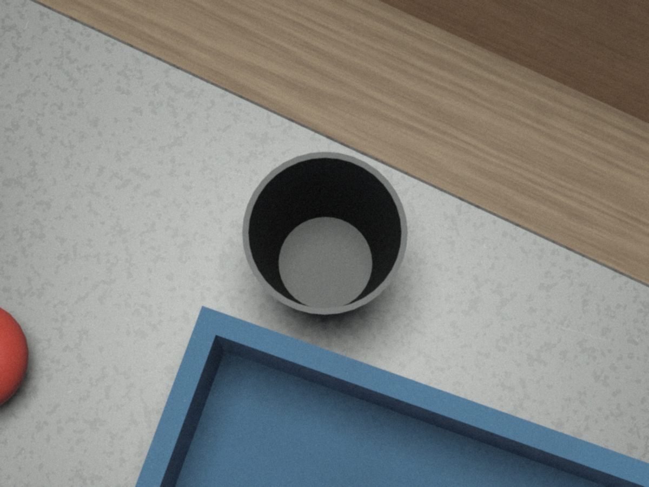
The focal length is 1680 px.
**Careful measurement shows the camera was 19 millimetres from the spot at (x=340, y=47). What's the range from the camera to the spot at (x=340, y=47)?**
About 1758 millimetres, going by the photo. Is 19 millimetres a typo?

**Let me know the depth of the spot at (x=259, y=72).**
1753 millimetres

